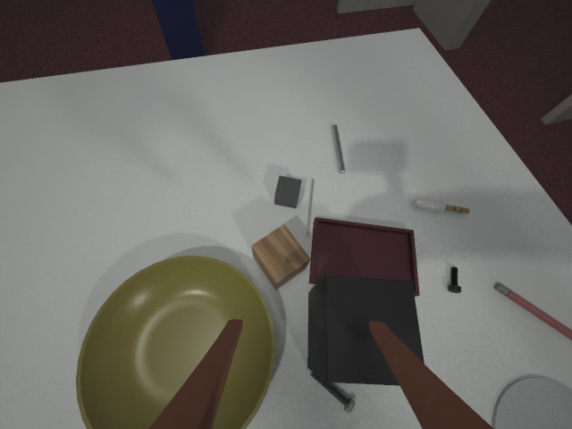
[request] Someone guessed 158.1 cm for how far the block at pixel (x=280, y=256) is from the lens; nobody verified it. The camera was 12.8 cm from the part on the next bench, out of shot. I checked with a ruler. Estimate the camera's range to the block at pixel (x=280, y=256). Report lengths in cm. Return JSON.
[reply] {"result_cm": 23.2}
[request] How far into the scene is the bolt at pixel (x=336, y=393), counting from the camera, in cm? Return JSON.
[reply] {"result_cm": 22.1}
